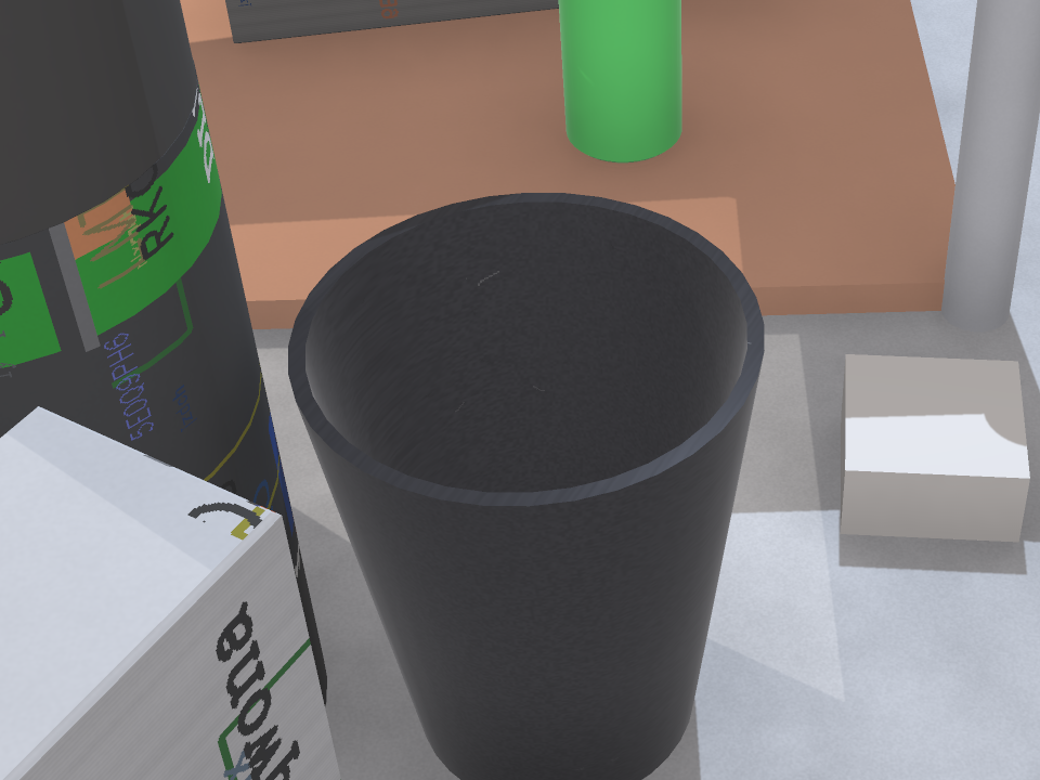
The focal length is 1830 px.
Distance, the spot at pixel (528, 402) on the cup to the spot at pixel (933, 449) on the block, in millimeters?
96
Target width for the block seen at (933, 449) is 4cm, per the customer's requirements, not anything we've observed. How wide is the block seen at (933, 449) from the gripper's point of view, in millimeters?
42
